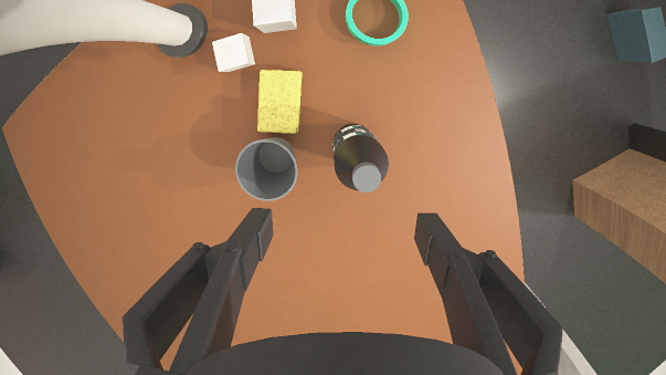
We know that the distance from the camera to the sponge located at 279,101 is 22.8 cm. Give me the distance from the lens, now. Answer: 22.8 cm.
